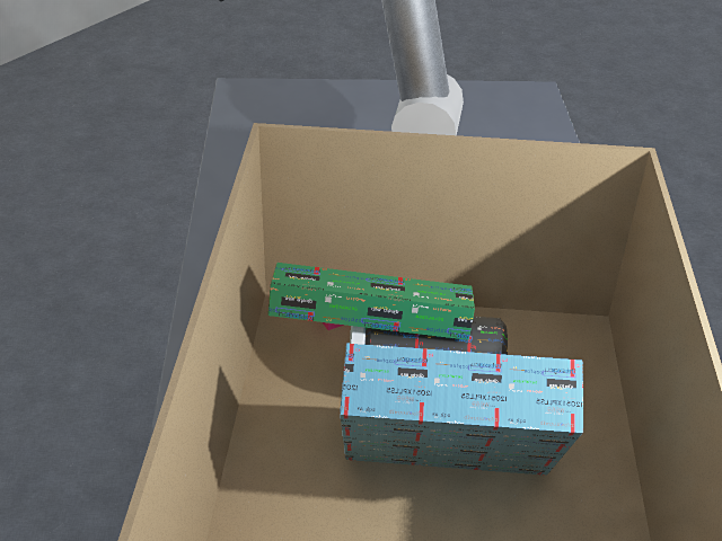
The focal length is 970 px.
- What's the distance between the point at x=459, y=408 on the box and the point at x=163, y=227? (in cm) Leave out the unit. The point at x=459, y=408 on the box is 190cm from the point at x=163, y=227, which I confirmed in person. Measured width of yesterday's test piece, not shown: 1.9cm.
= 190
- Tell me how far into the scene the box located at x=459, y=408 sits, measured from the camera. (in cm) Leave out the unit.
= 77
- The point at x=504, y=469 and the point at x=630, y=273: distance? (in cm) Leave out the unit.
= 25.7
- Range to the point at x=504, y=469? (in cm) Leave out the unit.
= 90.9
